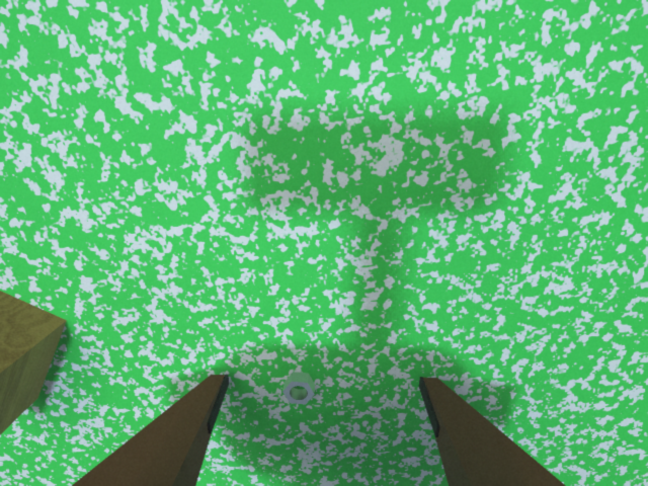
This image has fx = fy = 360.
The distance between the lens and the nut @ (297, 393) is 0.13 m.
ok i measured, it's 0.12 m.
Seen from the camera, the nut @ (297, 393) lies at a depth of 0.12 m.
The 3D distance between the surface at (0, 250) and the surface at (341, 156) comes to 0.1 m.
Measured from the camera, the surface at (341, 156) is 0.09 m away.
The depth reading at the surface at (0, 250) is 0.11 m.
